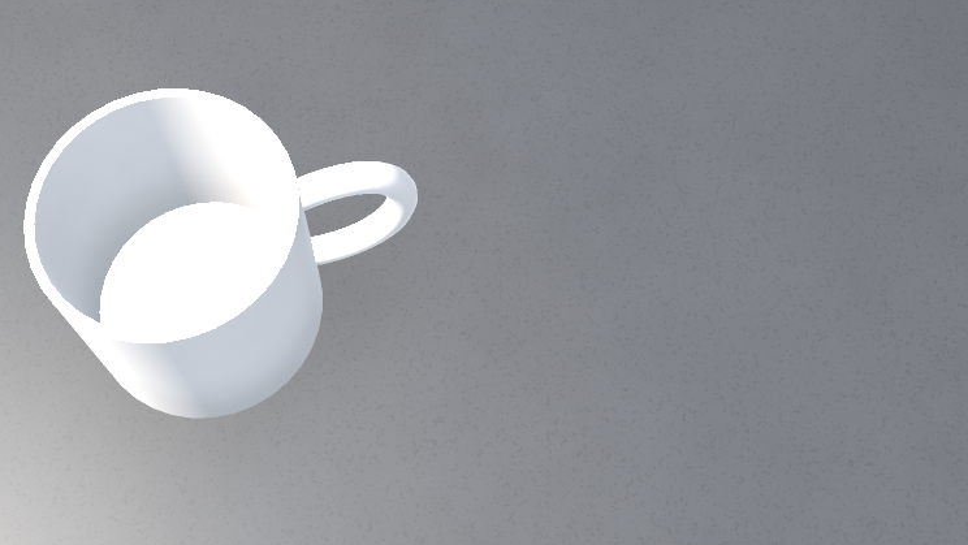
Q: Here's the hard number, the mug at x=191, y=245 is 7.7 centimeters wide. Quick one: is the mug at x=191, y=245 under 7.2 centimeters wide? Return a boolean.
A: false
